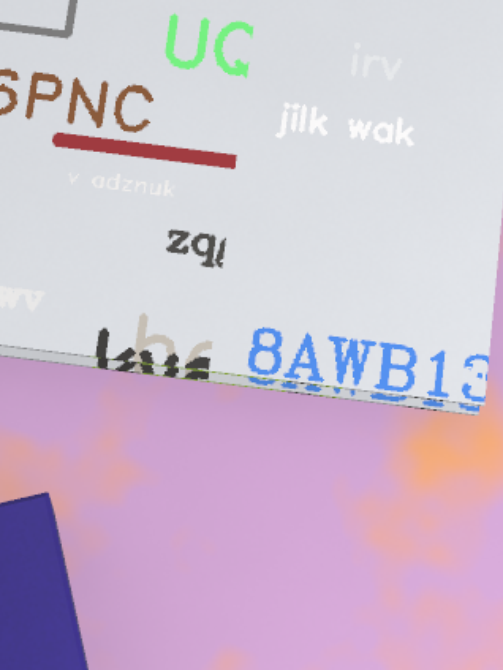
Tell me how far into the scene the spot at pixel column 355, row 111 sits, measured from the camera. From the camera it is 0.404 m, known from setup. 0.404 m.
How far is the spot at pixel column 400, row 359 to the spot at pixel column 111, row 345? Approximately 0.05 m.
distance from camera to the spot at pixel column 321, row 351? Approximately 0.393 m.
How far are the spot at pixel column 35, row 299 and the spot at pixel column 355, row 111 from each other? Approximately 0.066 m.
